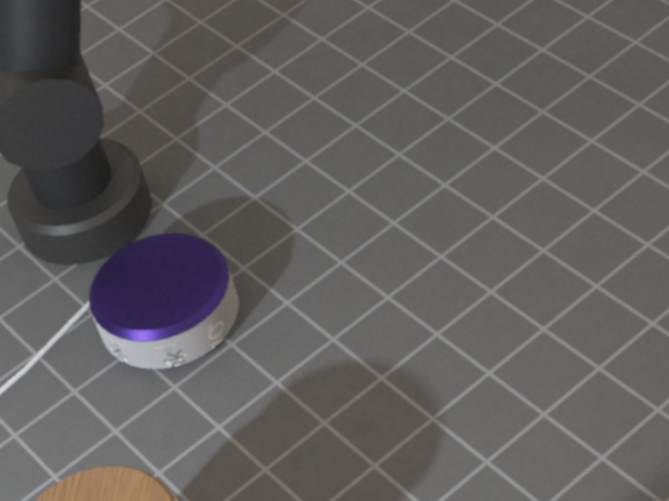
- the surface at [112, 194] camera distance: 102.8cm
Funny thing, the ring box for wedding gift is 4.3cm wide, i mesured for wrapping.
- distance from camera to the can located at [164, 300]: 95.7cm
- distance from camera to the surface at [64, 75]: 95cm
